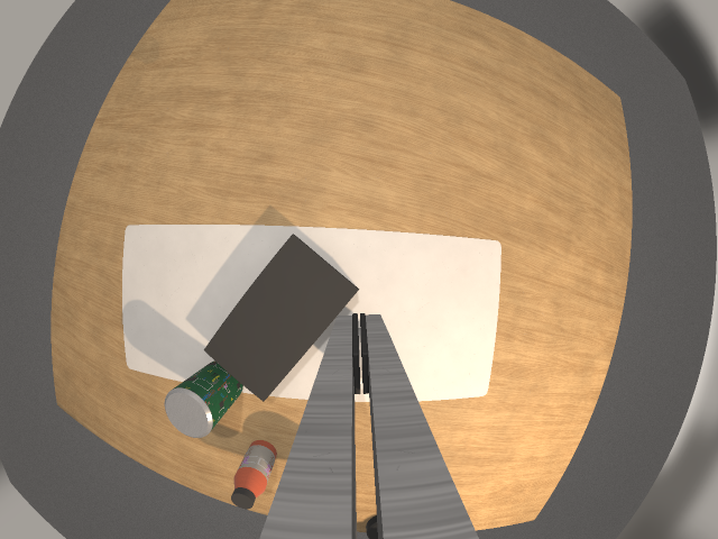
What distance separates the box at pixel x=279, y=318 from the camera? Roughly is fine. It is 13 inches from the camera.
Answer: 13 inches
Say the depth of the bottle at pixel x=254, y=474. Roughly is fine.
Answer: 11 inches
